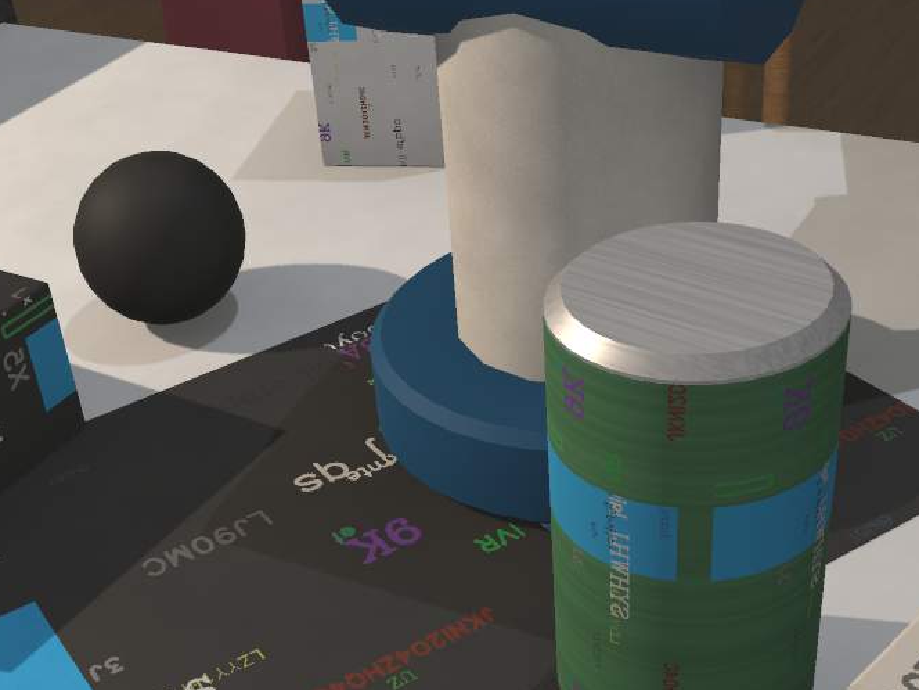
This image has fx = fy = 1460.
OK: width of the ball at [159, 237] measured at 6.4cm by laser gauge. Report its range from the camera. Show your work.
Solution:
Actual size = 6.4 cm (from the question)
Opposite edges: (74, 237), (244, 237)
Size in pixels = 244 - 74 = 170 px
Depth = focal length * actual size / size in pixels = 1460 * 6.4 / 170 = 55.0 cm
